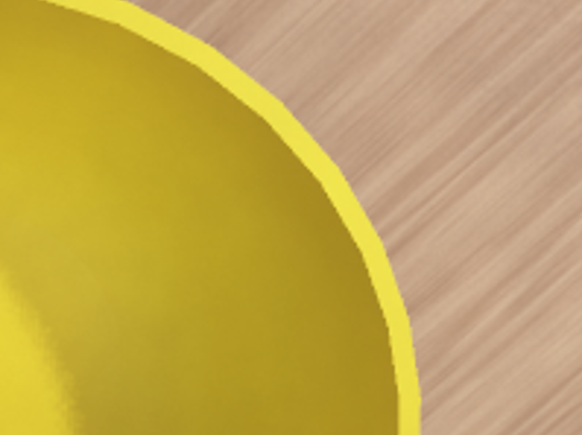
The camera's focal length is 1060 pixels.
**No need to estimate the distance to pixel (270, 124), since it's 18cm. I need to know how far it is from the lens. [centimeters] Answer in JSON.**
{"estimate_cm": 18}

